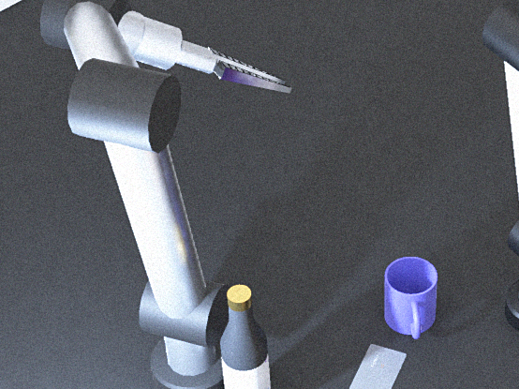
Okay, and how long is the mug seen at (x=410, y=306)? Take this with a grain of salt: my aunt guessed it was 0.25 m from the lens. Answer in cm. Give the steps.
Distance ≈ 205.7 cm
Edges: (408, 333), (412, 257)
Size in the image = sqrt((412 - 408)^2 + (333 - 257)^2) = 76 px
Focal length ≈ 1450 px
True size = distance * size in the image / focal length = 205.7 * 76 / 1450 = 10.8 cm
